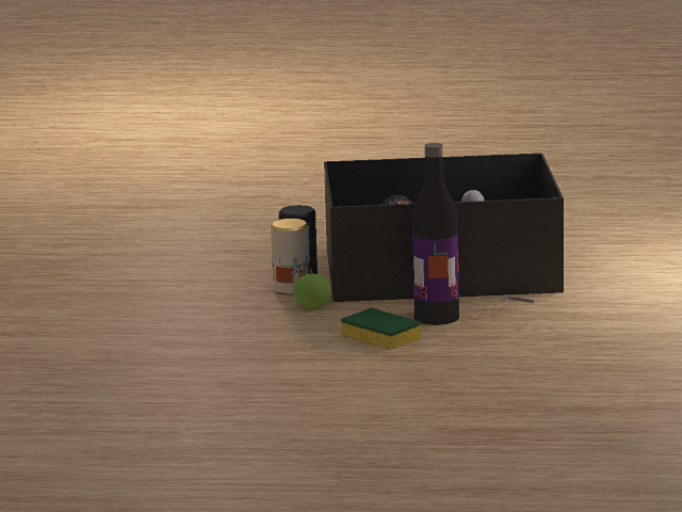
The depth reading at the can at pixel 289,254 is 4.23 meters.
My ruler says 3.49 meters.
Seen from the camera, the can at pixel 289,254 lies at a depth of 3.49 meters.
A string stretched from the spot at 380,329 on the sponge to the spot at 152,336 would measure 0.32 meters.
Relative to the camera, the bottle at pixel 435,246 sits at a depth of 3.33 meters.
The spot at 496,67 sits 4.84 meters from the camera.
